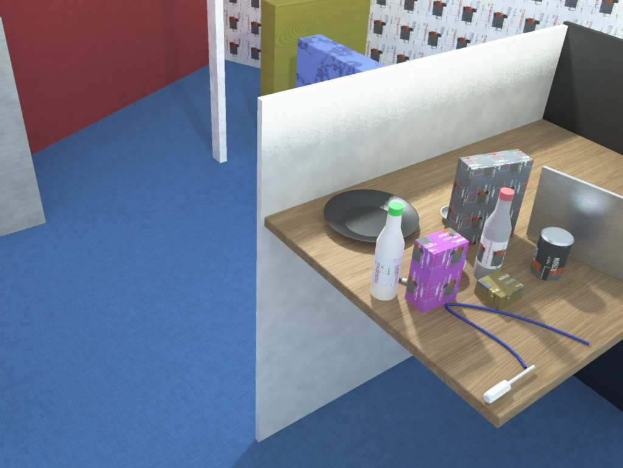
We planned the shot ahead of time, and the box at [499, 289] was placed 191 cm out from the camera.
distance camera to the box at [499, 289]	191 cm
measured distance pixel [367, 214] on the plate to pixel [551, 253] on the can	63 cm
